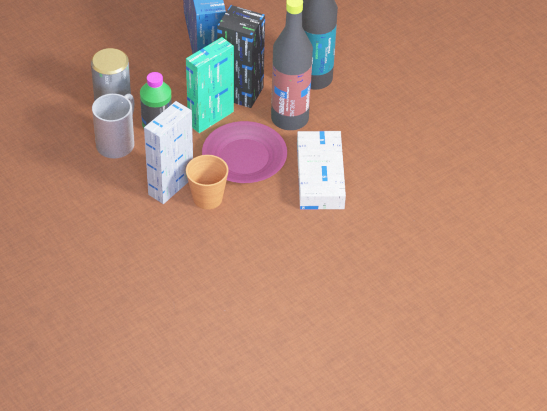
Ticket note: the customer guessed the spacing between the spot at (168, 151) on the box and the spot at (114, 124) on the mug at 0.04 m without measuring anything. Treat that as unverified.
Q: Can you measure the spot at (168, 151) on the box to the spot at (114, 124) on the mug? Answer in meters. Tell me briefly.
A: Roughly 0.15 m in a straight line.
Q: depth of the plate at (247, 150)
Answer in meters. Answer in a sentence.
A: It's roughly 2.88 m from the lens.
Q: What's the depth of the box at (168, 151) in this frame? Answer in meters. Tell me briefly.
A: 2.71 m from the camera.
